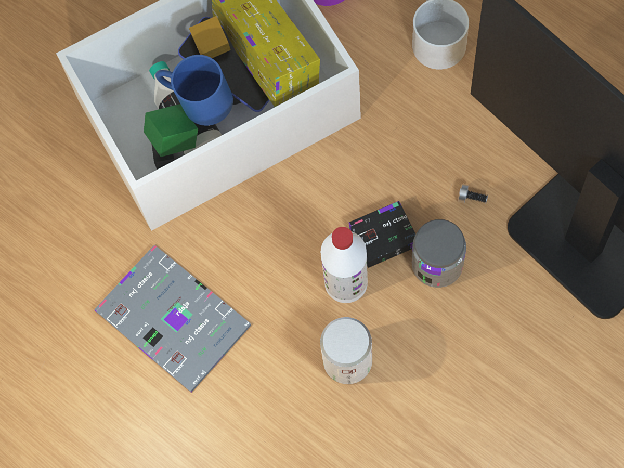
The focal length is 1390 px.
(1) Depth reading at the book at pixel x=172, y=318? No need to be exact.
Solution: ~2.1 meters
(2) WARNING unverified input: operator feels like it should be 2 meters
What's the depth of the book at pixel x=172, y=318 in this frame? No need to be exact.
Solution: ~2.1 meters
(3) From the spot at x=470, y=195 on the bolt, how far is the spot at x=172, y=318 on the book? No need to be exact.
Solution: ~0.5 meters
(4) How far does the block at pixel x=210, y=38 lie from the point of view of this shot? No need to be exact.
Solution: ~2.1 meters
